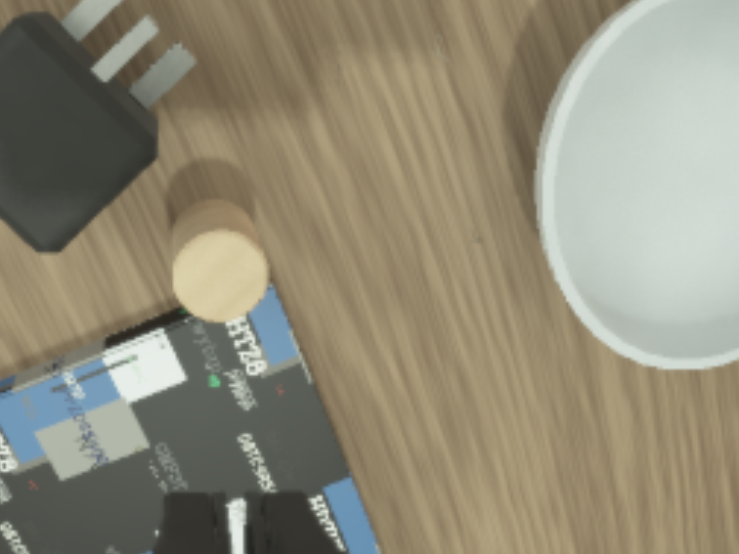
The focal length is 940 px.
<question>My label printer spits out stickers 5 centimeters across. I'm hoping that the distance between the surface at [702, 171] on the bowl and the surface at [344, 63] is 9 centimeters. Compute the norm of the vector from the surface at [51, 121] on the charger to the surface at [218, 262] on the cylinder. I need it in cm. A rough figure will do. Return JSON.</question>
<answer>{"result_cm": 5}</answer>
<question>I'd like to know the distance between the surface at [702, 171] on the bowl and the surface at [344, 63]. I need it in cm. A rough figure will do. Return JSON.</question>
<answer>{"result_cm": 10}</answer>
